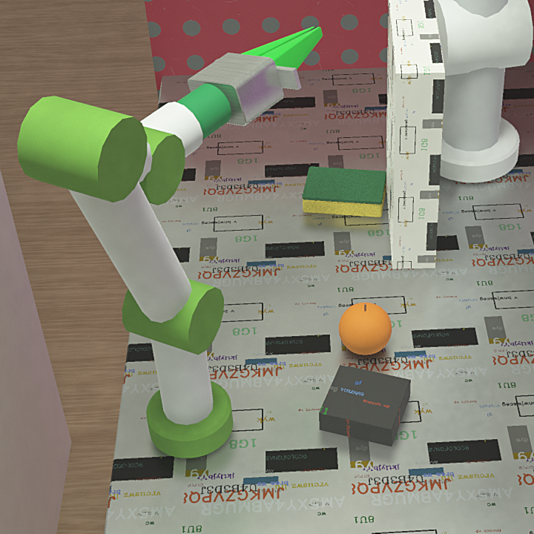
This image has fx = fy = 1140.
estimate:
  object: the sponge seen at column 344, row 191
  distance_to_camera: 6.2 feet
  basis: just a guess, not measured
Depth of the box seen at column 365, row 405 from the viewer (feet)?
approx. 4 feet
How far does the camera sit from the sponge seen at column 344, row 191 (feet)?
approx. 4.9 feet
